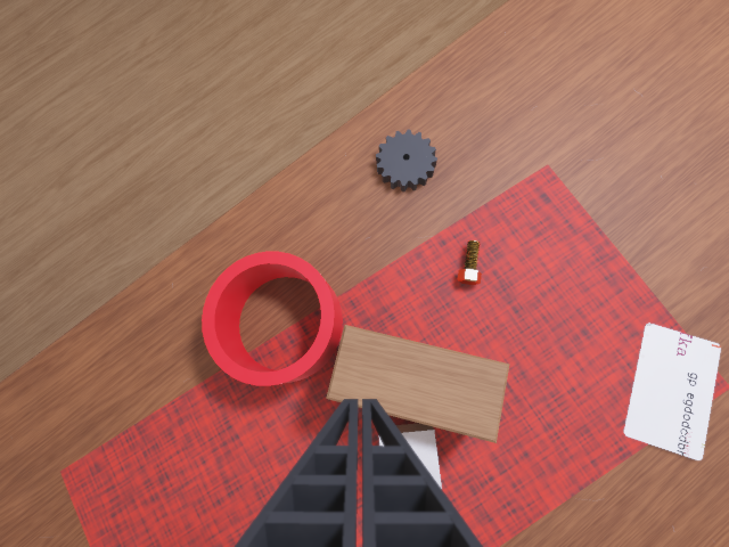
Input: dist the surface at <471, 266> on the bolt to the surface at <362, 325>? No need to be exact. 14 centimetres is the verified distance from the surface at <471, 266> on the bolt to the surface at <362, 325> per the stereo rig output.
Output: 14 centimetres
